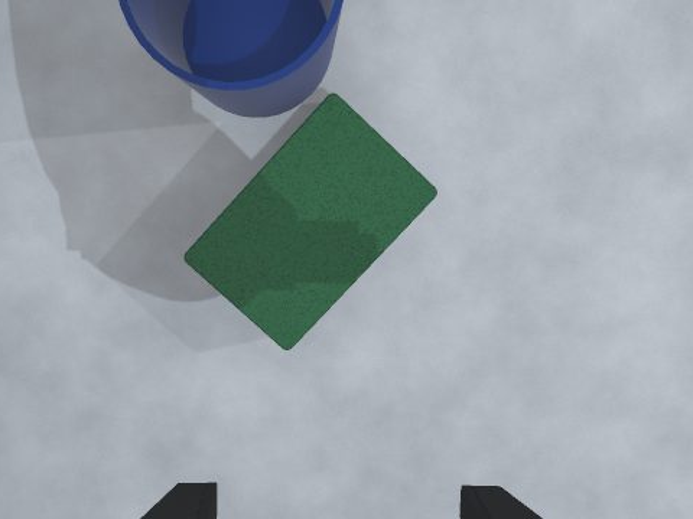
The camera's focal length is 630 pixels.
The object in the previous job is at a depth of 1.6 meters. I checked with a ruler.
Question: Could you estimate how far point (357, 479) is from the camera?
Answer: 0.372 meters

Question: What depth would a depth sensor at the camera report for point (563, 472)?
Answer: 0.379 meters

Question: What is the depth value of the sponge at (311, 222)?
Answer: 0.313 meters

